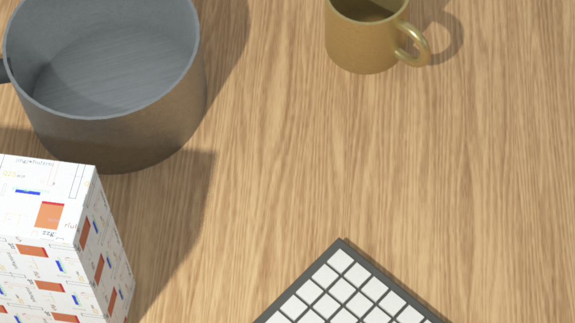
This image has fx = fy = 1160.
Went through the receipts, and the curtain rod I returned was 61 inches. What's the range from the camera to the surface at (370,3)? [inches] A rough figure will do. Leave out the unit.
44
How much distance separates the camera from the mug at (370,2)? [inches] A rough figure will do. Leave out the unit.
44
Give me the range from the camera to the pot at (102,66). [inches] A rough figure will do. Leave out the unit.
43
